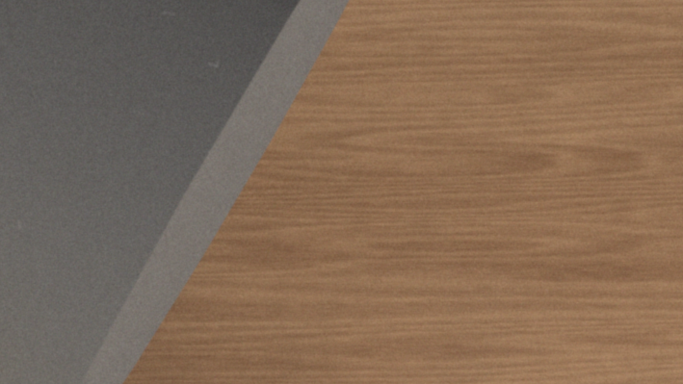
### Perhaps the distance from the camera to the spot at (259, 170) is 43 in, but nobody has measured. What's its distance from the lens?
59.7 in

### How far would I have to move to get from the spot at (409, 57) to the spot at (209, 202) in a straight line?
53.4 in

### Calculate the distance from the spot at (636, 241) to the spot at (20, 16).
55.5 in

